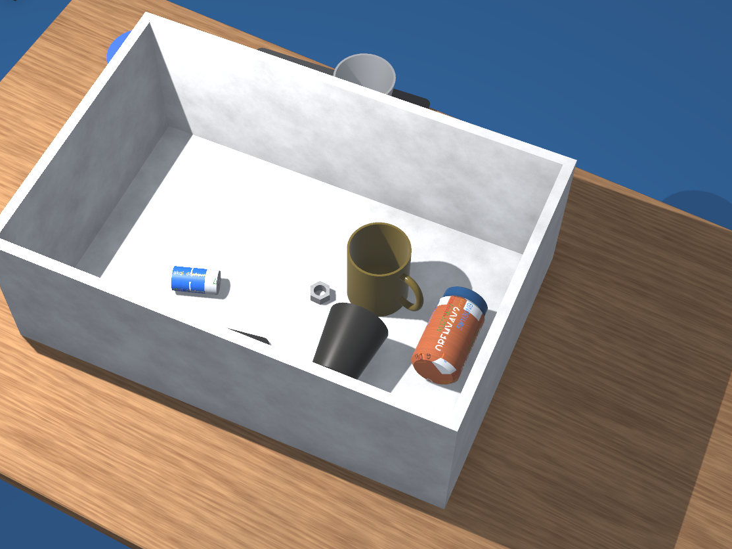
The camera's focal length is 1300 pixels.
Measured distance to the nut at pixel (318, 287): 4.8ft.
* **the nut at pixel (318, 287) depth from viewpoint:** 4.8ft
